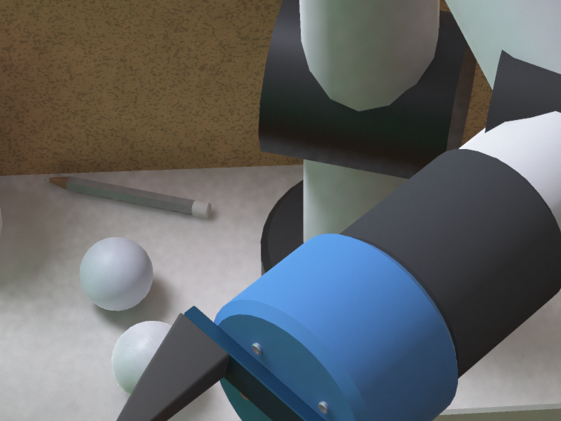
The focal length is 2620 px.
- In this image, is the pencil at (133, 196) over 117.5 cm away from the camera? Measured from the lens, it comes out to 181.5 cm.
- Yep
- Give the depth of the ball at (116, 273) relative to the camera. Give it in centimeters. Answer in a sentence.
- Relative to the camera, the ball at (116, 273) sits at a depth of 173.2 cm.
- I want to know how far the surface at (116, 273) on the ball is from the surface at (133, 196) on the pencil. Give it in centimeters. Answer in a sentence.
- In the real scene, the surface at (116, 273) on the ball and the surface at (133, 196) on the pencil are separated by 9.8 cm, point to point.
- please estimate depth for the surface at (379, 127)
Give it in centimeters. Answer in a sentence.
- The z-distance from the camera to the surface at (379, 127) is 157 cm.
